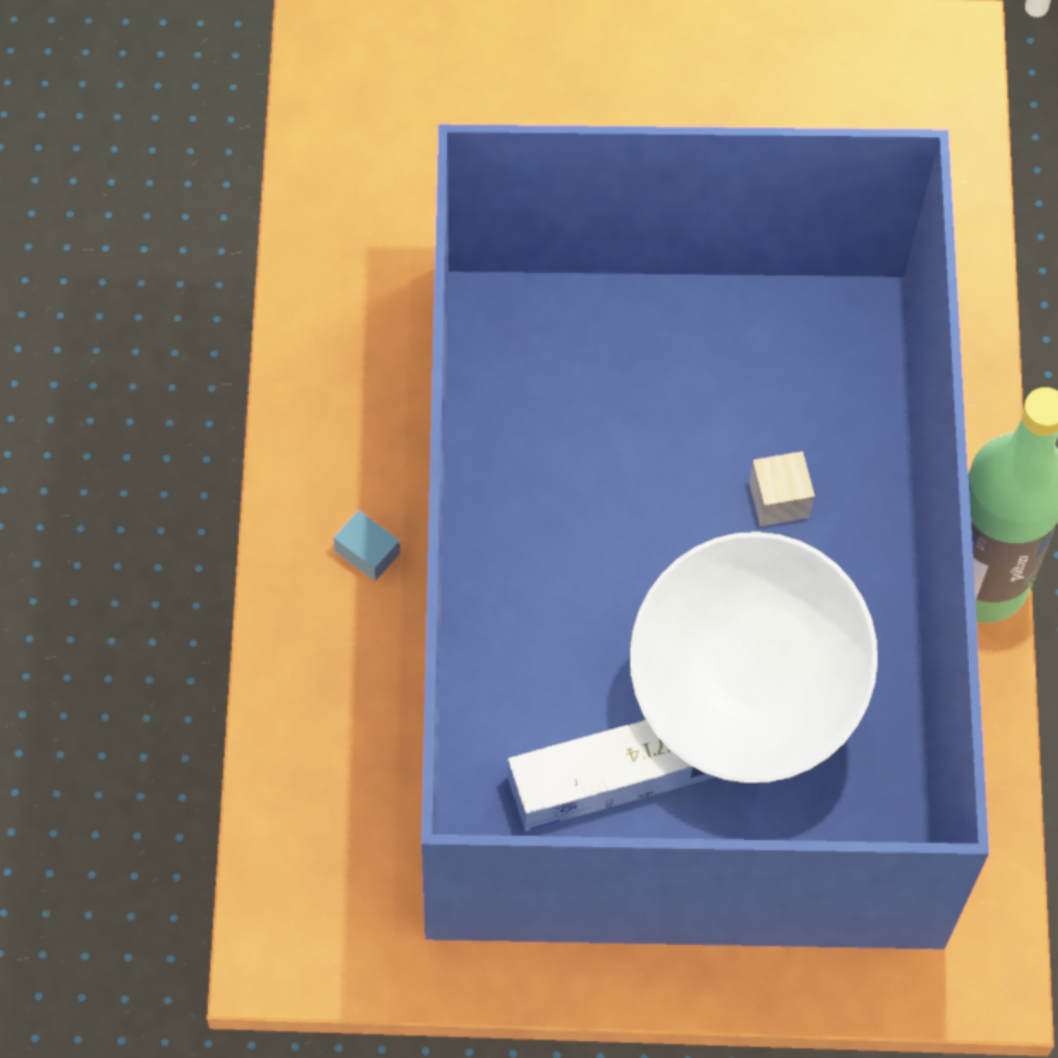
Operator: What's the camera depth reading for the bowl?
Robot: Roughly 241 cm
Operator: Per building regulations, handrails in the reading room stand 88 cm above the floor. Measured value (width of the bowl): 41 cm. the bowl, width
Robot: 41 cm
